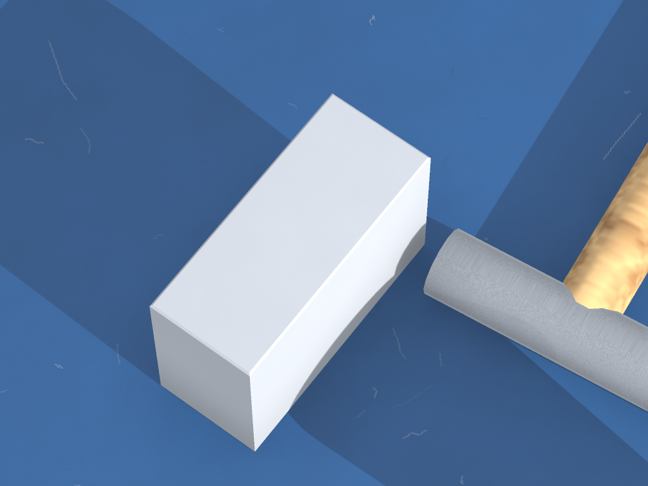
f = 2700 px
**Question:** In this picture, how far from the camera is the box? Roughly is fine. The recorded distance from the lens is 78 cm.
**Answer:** 78 cm

